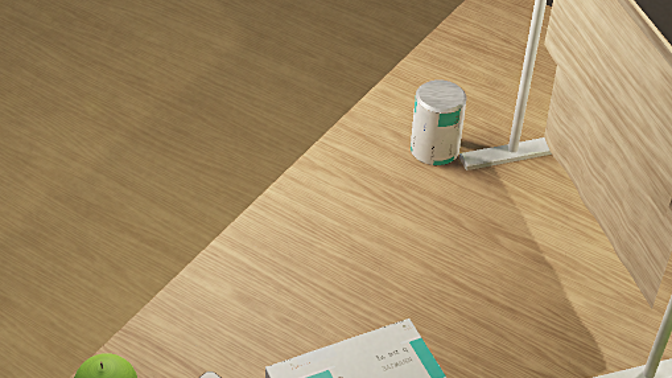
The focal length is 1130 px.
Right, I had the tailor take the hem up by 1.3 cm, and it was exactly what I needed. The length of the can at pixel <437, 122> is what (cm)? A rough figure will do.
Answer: 12 cm
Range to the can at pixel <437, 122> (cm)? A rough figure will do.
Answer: 162 cm
